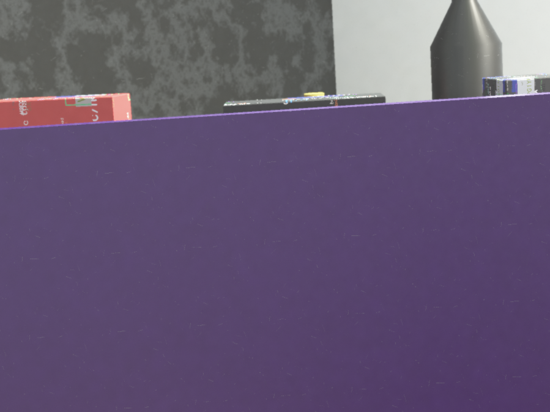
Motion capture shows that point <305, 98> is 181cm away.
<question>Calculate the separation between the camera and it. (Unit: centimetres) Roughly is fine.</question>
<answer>181cm</answer>
